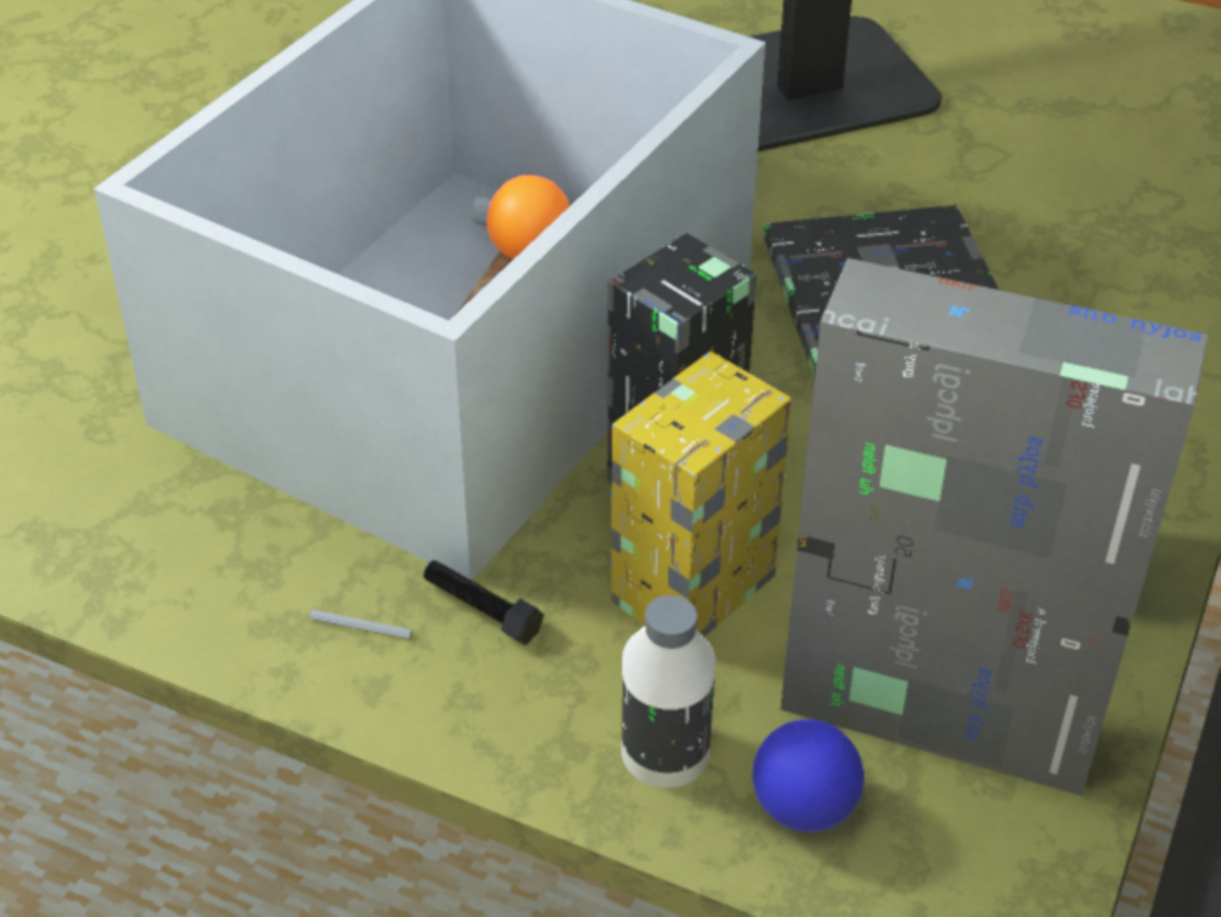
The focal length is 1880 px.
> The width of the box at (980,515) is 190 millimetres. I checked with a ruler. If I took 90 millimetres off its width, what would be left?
100 millimetres.
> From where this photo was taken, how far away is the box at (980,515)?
Roughly 1044 millimetres.
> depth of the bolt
Roughly 1269 millimetres.
